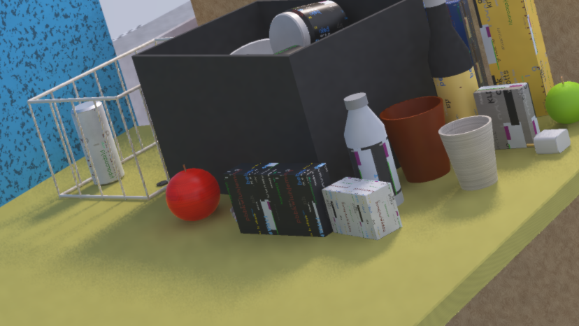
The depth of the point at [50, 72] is 2.88 metres.
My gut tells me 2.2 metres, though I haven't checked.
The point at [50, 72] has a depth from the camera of 2.88 metres.
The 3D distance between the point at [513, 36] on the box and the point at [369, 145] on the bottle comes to 0.33 metres.
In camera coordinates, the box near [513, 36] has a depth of 2.39 metres.
